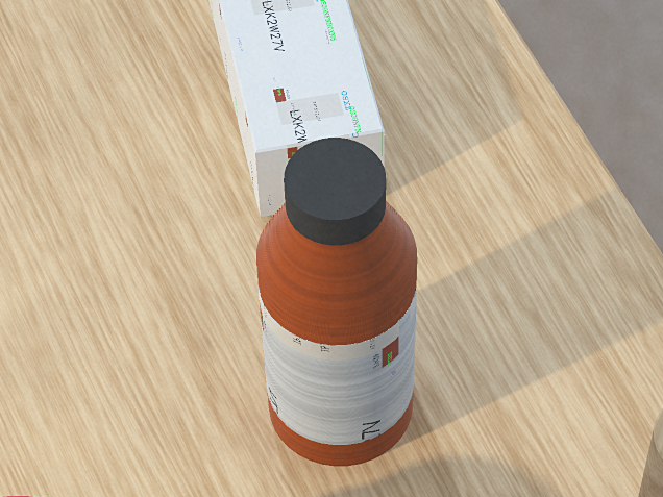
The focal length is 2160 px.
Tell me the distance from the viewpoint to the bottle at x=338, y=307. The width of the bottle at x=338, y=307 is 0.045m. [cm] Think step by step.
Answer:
Real span = 4.5 cm, as given
Edges: (260, 301), (415, 301)
Apparent span = 415 - 260 = 155 px
Depth = focal length * real span / apparent span = 2160 * 4.5 / 155 = 62.7 cm
